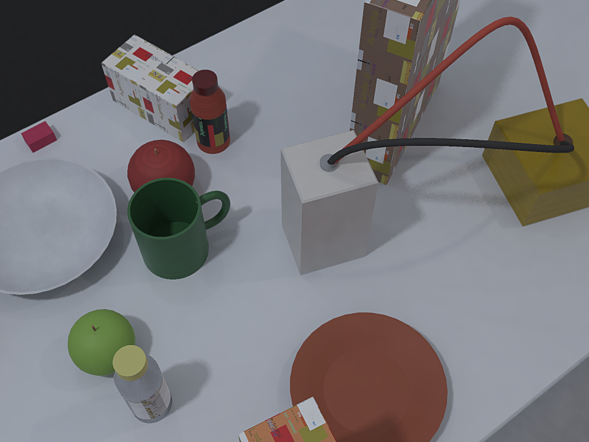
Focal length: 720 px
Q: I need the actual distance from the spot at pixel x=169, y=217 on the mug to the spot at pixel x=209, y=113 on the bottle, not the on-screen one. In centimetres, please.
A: 13.6cm
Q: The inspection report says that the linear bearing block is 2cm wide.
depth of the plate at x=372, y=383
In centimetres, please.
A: 77.7cm
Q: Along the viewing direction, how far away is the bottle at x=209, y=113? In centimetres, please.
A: 87.1cm
